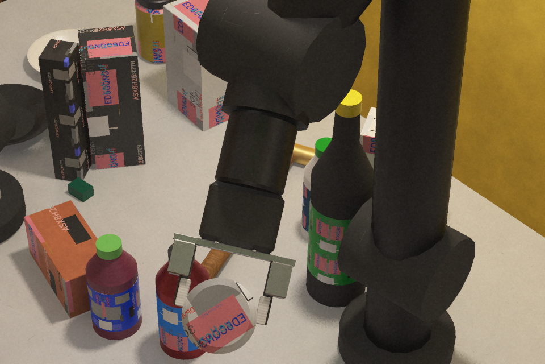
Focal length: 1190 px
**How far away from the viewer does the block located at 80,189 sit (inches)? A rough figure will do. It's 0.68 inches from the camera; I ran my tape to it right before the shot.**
I think there's been a mix-up: it looks like 64 inches, not 0.68 inches.

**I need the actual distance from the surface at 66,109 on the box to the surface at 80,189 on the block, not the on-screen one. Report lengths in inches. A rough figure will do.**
5 inches

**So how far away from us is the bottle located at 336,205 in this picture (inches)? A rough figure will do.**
54 inches

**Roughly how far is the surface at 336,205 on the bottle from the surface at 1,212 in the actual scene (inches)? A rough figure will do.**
18 inches

